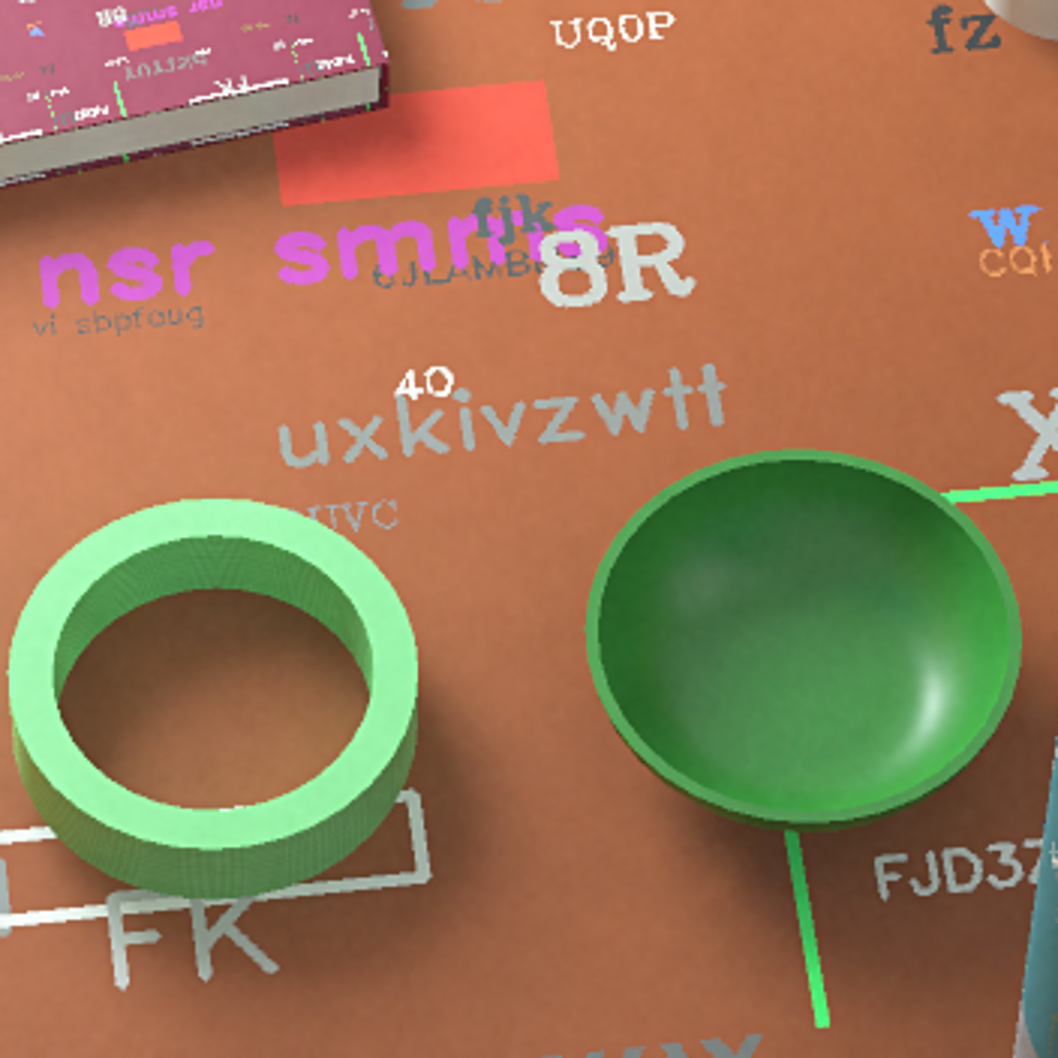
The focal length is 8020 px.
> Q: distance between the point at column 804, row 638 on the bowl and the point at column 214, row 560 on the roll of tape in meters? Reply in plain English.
0.14 m
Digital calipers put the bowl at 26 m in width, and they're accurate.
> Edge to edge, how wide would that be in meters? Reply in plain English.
It looks closer to 0.1 m, so I'd double-check that 26 m.
